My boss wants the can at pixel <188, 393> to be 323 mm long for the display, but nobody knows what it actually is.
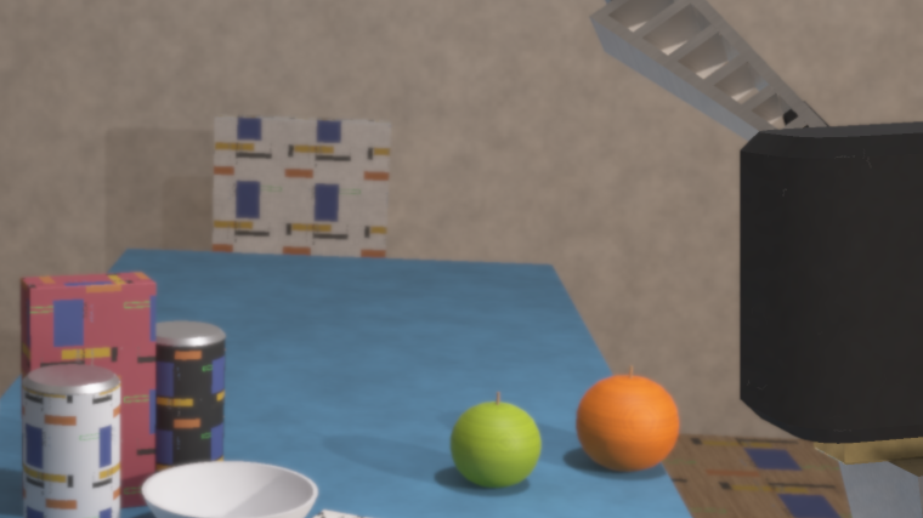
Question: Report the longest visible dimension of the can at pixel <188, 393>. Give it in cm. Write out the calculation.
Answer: Distance ≈ 121.4 cm
Opposite edges: (189, 464), (190, 322)
Apparent size = √((190 - 189)² + (464 - 322)²) = 142 px
Focal length ≈ 1580 px
True size = distance × apparent size / focal length = 121.4 × 142 / 1580 = 10.9 cm
